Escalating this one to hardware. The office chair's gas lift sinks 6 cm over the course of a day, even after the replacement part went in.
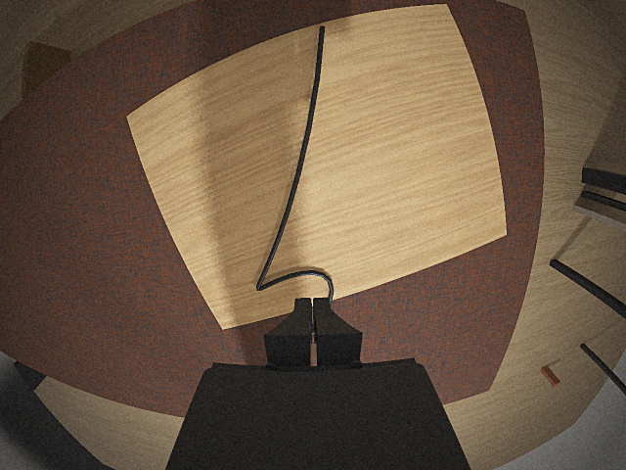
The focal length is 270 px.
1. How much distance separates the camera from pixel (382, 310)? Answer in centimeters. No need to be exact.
30 cm
